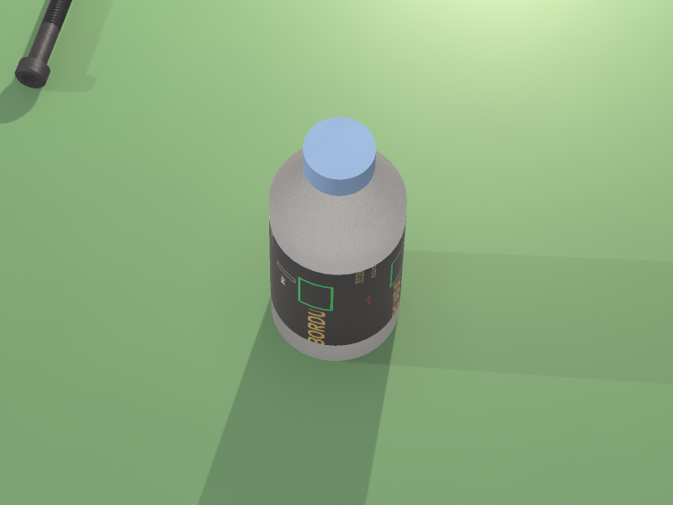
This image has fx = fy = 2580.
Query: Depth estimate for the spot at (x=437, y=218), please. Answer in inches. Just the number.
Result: 47
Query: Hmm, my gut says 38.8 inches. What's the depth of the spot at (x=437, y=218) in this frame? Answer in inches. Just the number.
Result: 47
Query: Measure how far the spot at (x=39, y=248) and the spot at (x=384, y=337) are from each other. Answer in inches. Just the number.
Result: 6.5
